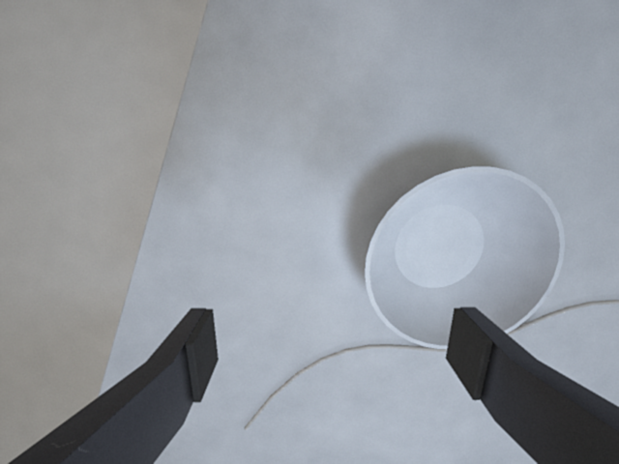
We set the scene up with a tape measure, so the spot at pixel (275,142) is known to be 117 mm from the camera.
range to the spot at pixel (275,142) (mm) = 117
